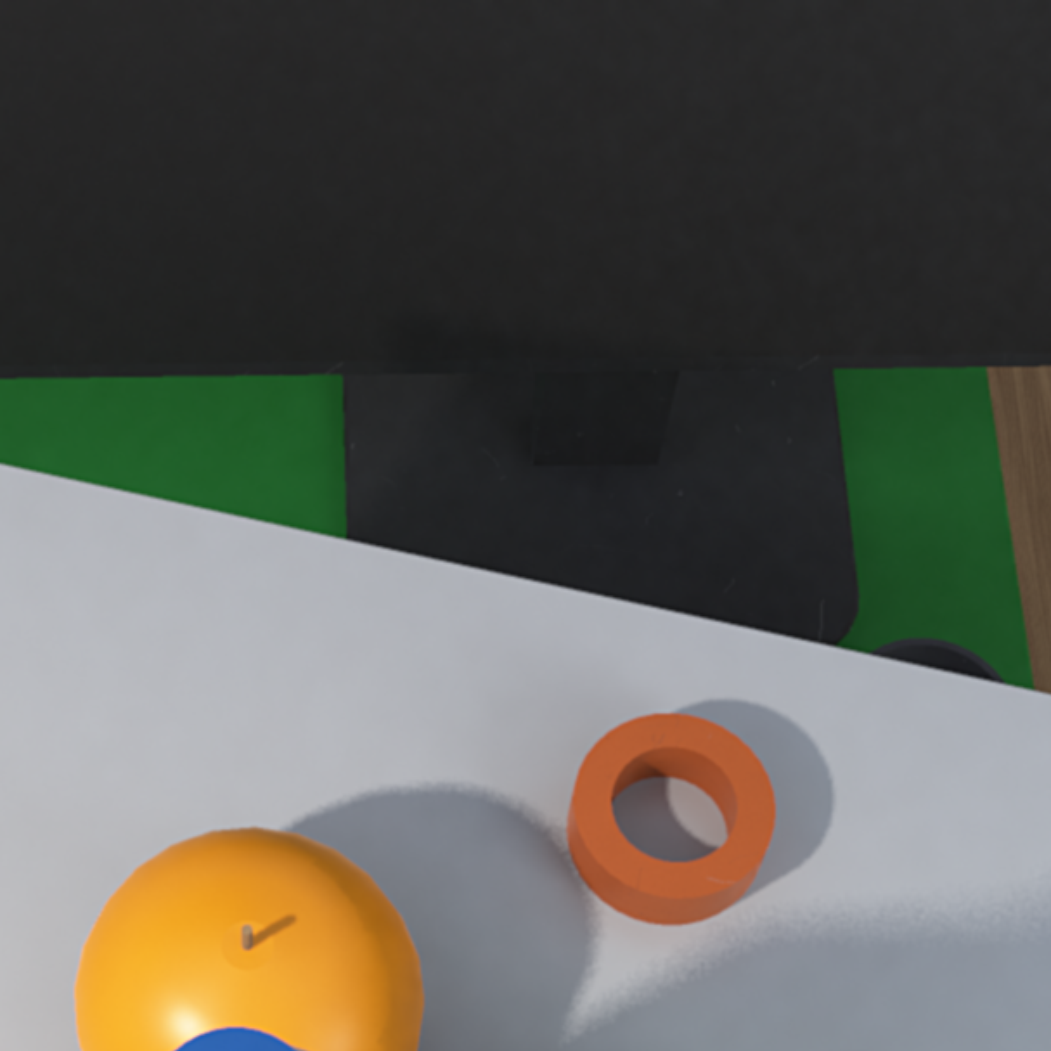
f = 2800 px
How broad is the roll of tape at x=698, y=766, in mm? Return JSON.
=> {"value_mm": 50}
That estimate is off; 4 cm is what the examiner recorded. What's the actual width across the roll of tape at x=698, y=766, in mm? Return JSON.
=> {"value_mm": 40}
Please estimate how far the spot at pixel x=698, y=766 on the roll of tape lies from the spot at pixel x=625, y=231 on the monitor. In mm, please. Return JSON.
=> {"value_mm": 309}
